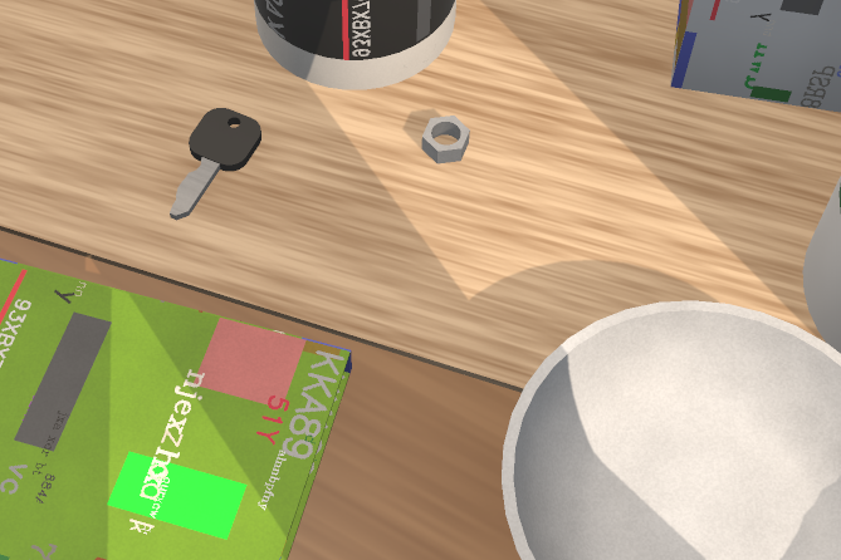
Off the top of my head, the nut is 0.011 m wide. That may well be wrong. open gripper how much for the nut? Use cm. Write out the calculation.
Distance ~ 43.9 cm
Edges: (424, 130), (466, 148)
Size in the image = sqrt((466 - 424)**2 + (148 - 130)**2) = 46 px
Focal length ~ 1440 px
Real size = distance * size in the image / focal length = 43.9 * 46 / 1440 = 1.4 cm
